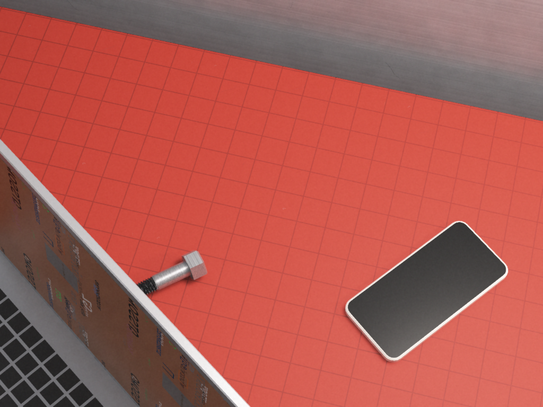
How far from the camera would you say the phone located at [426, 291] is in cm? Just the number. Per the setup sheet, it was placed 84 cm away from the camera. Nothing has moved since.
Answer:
84
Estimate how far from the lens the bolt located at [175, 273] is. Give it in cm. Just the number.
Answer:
83.7
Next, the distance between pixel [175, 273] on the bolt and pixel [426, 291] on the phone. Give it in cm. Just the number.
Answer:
18.9
